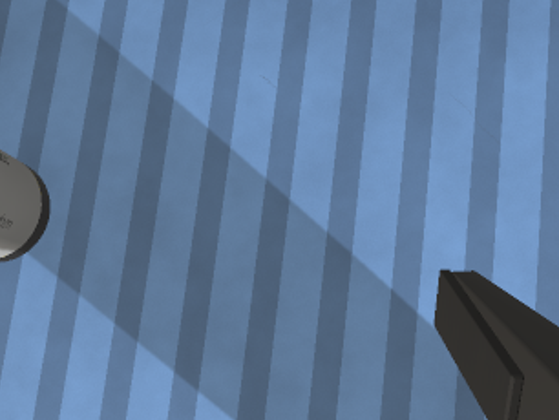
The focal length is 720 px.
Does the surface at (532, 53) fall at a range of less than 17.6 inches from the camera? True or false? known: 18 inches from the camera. False.
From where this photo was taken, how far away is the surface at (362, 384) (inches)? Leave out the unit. 16.8
